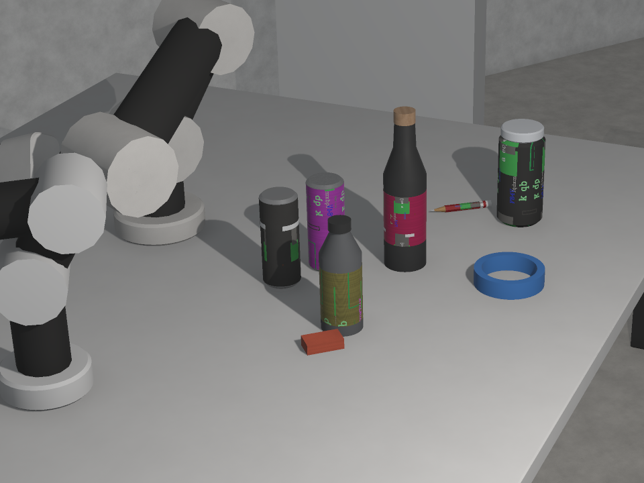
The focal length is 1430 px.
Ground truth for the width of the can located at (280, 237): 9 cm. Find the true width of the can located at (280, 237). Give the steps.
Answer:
True size: about 9.0 cm (from the question)
Answer: 9.0 cm
